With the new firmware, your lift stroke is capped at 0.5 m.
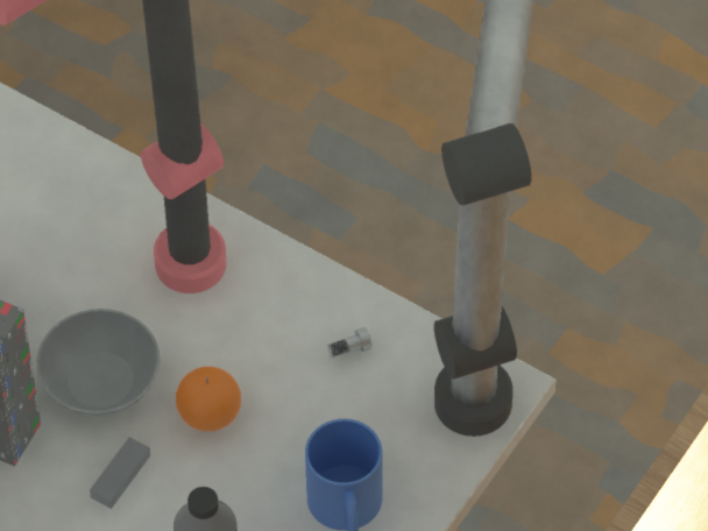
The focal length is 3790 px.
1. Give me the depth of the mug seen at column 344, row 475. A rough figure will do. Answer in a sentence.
The depth of the mug seen at column 344, row 475 is 3.9 m.
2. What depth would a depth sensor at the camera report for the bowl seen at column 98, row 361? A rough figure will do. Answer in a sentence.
The distance from the camera to the bowl seen at column 98, row 361 is 4 m.
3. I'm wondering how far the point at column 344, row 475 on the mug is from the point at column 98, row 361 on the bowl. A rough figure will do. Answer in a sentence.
Measured point to point, the point at column 98, row 361 on the bowl and the point at column 344, row 475 on the mug are 0.3 m apart.
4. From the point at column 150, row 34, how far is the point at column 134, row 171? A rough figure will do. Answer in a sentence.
Measured point to point, the point at column 150, row 34 and the point at column 134, row 171 are 0.5 m apart.
